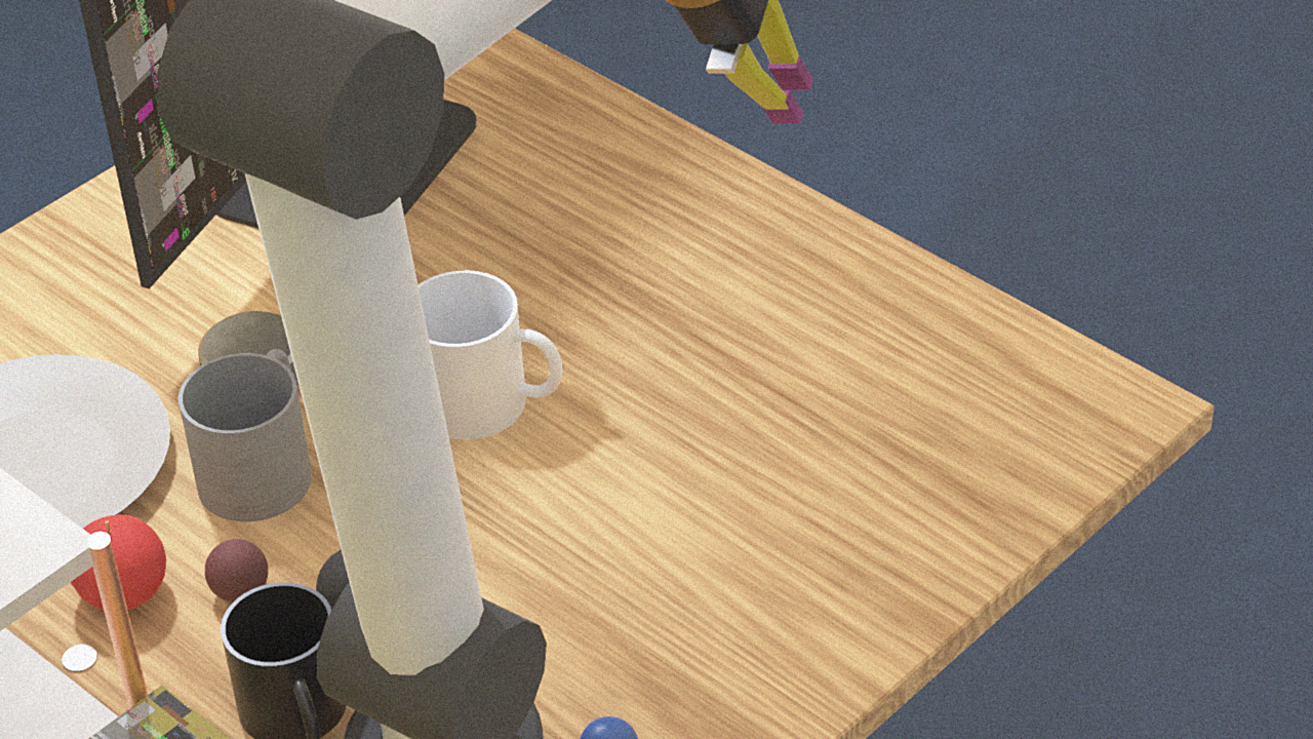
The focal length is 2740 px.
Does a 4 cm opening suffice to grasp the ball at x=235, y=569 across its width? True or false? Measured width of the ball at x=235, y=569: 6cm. False
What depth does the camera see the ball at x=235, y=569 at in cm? 266 cm
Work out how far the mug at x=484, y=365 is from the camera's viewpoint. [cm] 280 cm
